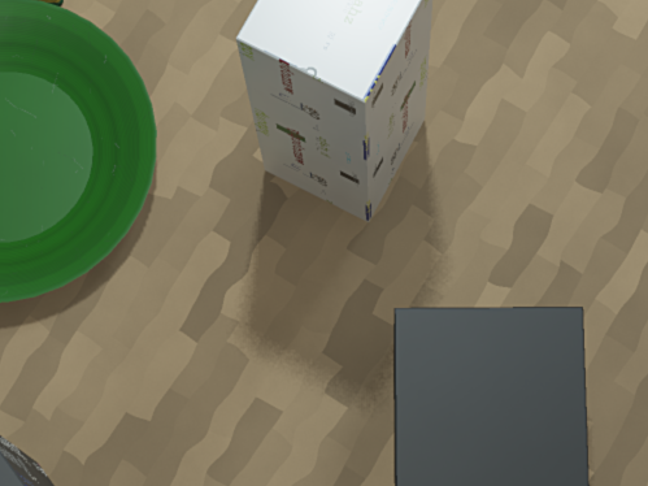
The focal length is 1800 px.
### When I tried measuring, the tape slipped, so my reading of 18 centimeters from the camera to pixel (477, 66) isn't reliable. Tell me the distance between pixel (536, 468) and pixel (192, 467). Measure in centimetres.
21 centimeters

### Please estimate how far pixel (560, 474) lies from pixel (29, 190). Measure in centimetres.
Close to 36 centimeters.

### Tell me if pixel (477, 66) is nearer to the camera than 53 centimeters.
No.

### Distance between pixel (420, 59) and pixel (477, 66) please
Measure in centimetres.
Estimated: 14 centimeters.

